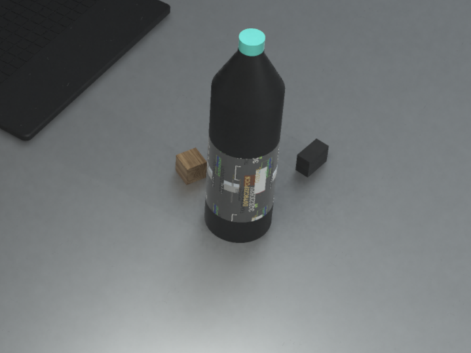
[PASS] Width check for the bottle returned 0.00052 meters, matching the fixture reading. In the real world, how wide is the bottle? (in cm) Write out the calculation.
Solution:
0.00052 meters can't be right, so I'll go by the picture.
Distance from the camera: about 162.3 cm
Opposite edges: (208, 133), (279, 138)
Size in the image = sqrt((279 - 208)^2 + (138 - 133)^2) = 71 px
Focal length: about 1350 px
Physical size = distance from the camera * size in the image / focal length = 162.3 * 71 / 1350 = 8.5 cm
